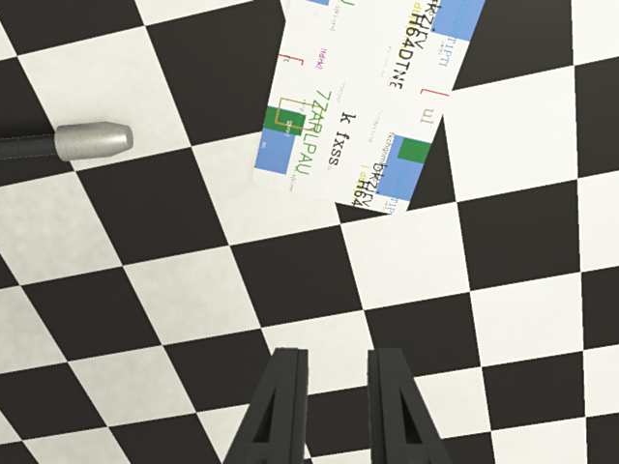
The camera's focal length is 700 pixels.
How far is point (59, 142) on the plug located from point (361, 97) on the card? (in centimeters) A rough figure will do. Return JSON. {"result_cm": 9}
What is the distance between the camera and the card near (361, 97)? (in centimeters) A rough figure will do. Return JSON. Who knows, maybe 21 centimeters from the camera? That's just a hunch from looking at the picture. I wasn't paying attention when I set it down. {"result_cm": 22}
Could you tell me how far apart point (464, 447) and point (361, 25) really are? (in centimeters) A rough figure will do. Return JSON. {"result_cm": 20}
